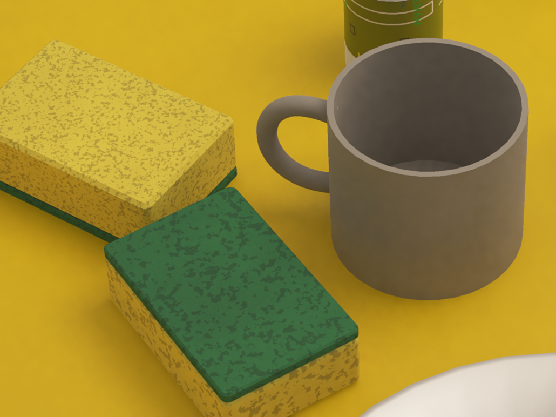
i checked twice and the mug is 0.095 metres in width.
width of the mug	0.095 metres
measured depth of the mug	1.051 metres
